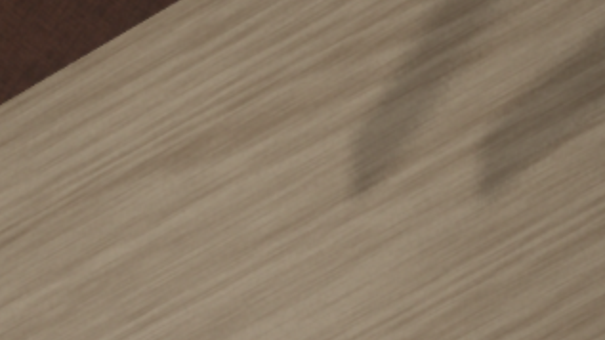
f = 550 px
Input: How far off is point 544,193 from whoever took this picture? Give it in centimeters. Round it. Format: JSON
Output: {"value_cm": 22}
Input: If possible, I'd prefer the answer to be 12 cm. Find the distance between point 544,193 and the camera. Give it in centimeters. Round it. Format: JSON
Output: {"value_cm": 22}
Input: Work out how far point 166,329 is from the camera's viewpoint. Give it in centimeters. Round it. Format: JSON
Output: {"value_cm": 20}
